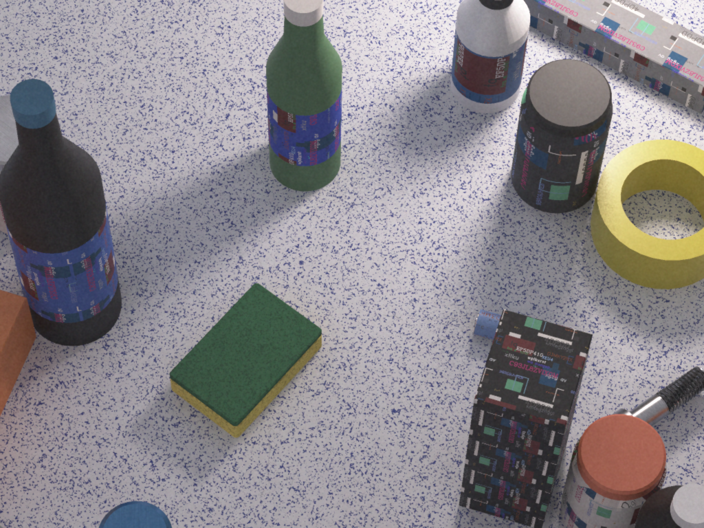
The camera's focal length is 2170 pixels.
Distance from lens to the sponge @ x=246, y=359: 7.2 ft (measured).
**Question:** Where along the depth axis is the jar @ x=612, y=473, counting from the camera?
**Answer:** 6.7 ft

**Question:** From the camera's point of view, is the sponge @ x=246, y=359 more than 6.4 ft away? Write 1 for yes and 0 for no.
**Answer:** 1

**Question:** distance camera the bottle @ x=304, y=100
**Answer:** 7.2 ft

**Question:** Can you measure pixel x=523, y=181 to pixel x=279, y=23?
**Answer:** 1.2 ft

